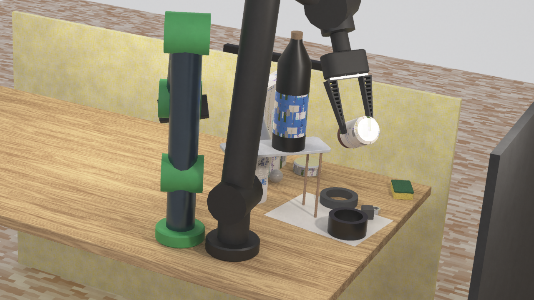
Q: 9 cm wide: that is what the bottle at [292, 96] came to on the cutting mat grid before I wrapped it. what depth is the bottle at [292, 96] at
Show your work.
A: Actual span = 9.0 cm (your figure)
Endpoints: (276, 90), (309, 92)
Span in the image = sqrt((309 - 276)**2 + (92 - 90)**2) = 33 px
Focal length ~ 1010 px
Distance from the camera = focal length * actual span / span in the image = 1010 * 9.0 / 33 = 275.5 cm
